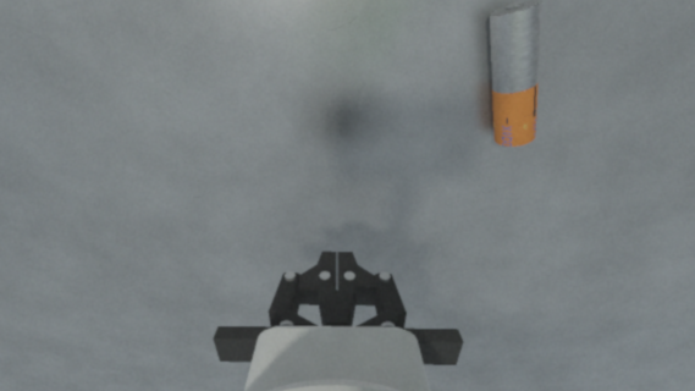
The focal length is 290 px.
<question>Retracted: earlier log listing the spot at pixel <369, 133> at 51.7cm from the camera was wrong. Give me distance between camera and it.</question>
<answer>approx. 18.9cm</answer>
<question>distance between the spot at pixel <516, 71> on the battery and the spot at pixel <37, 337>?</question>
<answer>approx. 53cm</answer>
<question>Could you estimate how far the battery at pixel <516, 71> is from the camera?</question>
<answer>approx. 15cm</answer>
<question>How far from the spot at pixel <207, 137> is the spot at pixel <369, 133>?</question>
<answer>approx. 10.6cm</answer>
